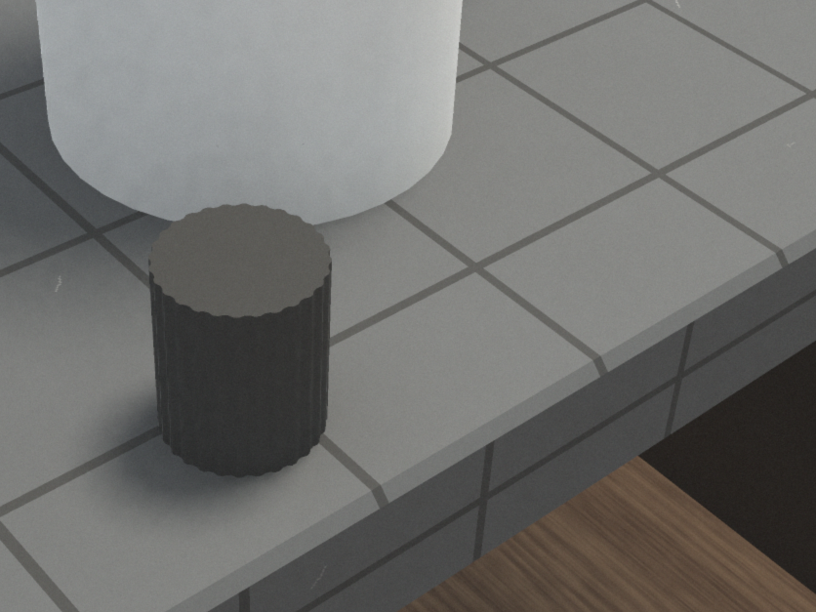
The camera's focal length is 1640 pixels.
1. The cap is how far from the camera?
approx. 21.3 cm
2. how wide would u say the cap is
approx. 2.4 cm
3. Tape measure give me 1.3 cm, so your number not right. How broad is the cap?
1.3 cm
